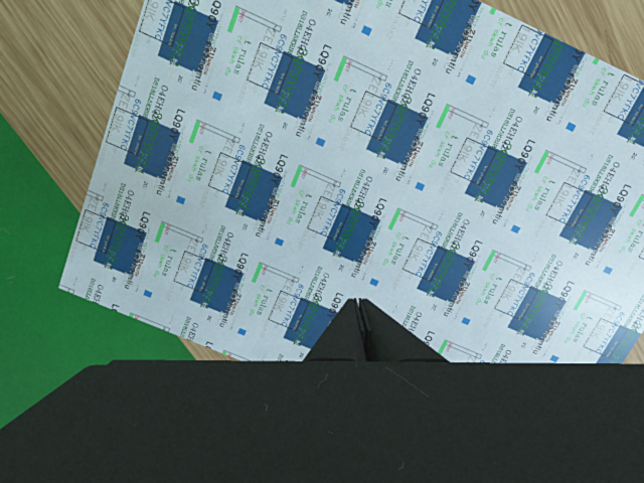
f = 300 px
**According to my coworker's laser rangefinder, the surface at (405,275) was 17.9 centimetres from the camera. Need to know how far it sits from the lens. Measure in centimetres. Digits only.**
17.9

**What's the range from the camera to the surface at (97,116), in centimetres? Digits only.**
16.7

